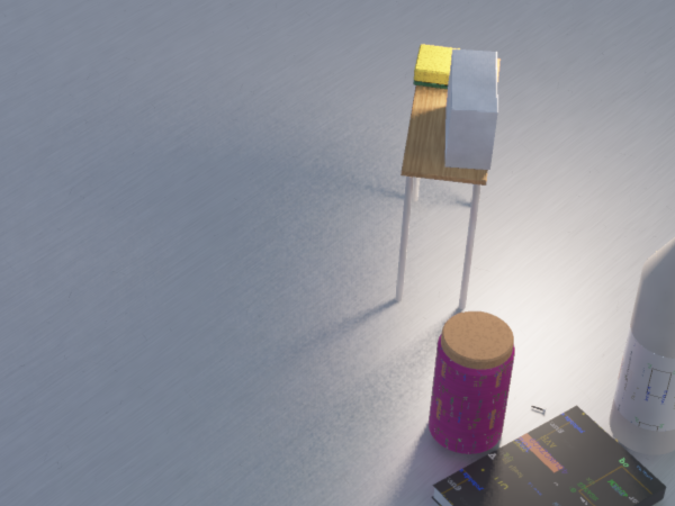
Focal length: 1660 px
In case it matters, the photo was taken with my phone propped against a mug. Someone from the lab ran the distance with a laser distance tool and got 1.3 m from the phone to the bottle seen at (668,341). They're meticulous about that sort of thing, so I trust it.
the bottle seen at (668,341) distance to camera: 1.3 m
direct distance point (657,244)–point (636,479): 0.3 m
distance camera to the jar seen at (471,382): 1.3 m
